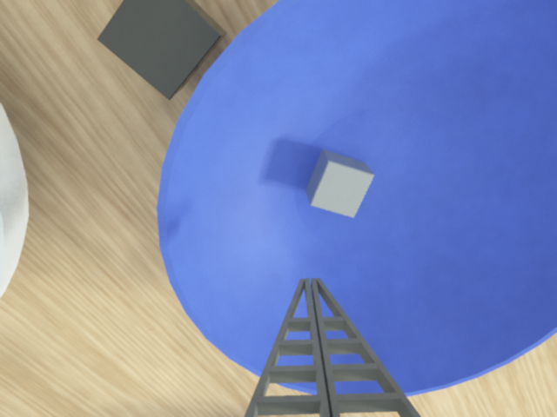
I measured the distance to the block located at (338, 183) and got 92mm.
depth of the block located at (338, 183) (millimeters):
92
